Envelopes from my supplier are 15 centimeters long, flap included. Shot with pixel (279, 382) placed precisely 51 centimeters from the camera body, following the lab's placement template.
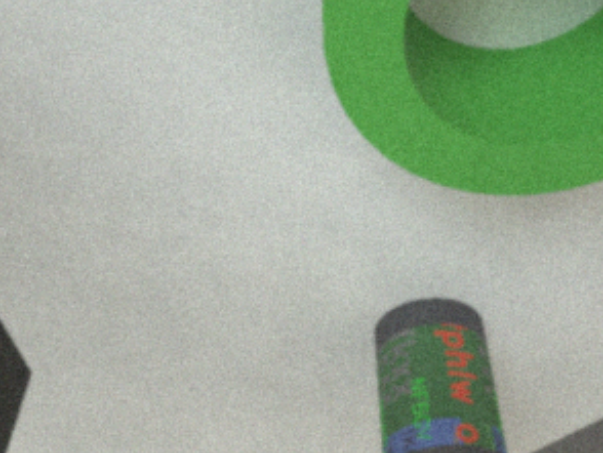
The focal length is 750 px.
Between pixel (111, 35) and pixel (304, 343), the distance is 23 centimeters.
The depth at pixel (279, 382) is 51 centimeters.
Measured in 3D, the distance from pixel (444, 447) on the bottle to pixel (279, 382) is 16 centimeters.
